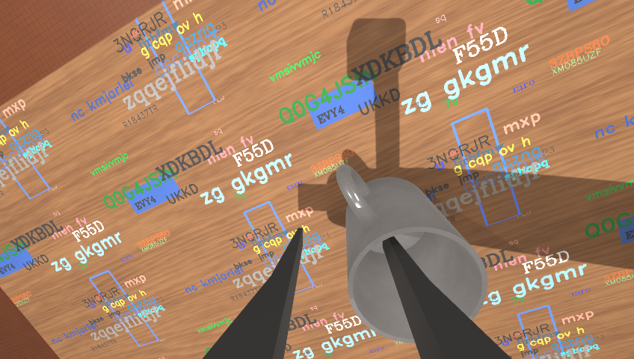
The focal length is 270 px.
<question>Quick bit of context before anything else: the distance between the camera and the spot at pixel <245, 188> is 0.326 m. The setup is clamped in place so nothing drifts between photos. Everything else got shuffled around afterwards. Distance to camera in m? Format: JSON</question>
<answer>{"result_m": 0.326}</answer>
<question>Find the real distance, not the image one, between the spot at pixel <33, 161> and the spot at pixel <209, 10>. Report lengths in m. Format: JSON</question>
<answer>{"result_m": 0.295}</answer>
